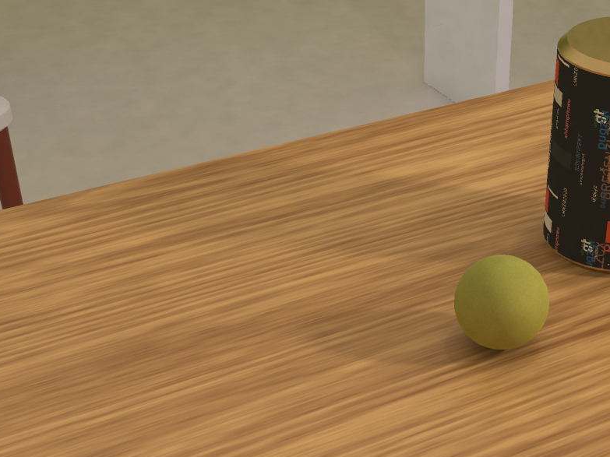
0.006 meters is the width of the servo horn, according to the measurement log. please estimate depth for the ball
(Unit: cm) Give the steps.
Physical size ≈ 4.1 cm
Opposite edges: (454, 302), (548, 302)
Apparent size = 548 − 454 = 94 px
Focal length ≈ 1200 px
Distance from the camera = focal length × physical size ÷ apparent size = 1200 × 4.1 ÷ 94 = 52.3 cm
